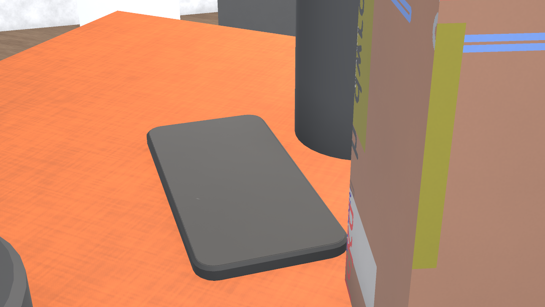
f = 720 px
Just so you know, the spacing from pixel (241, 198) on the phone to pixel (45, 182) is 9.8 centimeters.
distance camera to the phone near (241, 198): 31.4 centimeters.
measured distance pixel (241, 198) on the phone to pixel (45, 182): 9.8 centimeters.
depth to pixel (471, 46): 14.5 centimeters.
